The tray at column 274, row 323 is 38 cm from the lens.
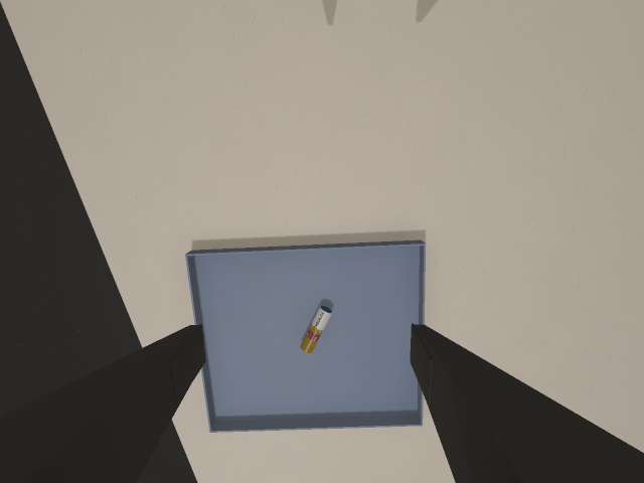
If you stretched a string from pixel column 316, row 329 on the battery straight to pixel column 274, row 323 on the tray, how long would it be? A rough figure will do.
I get 5 cm.

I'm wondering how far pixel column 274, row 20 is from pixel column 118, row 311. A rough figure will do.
I get 113 cm.

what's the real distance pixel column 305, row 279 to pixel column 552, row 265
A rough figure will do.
27 cm

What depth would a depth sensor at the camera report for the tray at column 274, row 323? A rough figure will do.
The stated value is 38 cm.

